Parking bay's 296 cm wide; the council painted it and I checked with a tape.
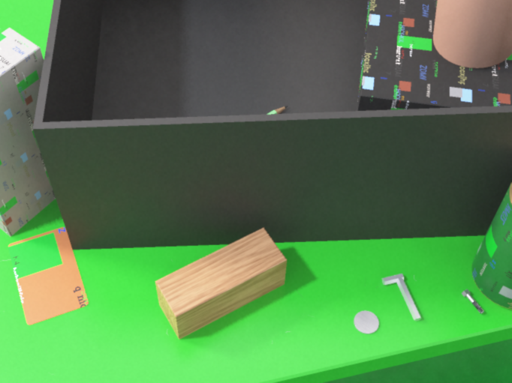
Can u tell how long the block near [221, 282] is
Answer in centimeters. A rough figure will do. 11
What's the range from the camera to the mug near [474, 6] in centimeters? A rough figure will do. 67
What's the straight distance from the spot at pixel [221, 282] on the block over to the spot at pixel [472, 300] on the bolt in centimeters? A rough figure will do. 22
